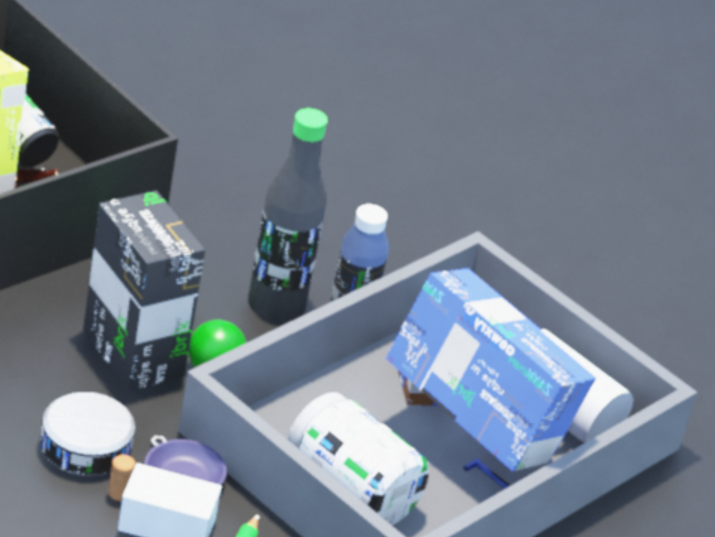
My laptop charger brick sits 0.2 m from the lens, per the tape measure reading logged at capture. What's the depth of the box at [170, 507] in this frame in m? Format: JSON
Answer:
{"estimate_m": 2.42}
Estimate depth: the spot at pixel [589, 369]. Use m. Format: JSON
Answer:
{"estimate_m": 2.64}
